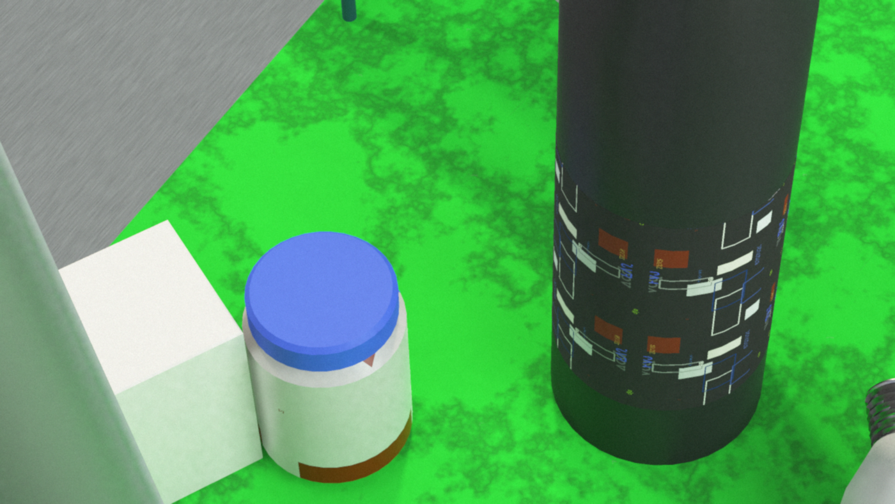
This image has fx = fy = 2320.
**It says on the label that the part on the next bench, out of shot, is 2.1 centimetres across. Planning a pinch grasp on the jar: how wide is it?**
about 6.2 centimetres

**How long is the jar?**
about 10.5 centimetres

